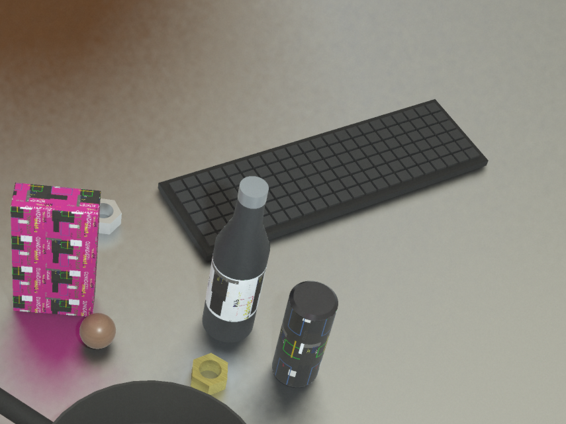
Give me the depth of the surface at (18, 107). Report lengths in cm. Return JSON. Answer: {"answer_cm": 158}
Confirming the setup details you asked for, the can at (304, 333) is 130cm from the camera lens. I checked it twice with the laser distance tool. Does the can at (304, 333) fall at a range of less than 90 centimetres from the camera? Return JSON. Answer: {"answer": false}
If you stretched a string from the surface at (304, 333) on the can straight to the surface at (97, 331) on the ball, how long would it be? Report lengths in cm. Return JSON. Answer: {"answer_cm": 24}
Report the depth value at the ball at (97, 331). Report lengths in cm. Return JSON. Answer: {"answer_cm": 135}
